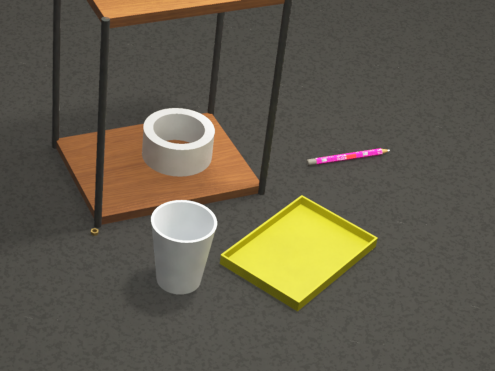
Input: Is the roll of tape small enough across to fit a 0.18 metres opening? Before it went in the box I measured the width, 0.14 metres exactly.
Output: yes
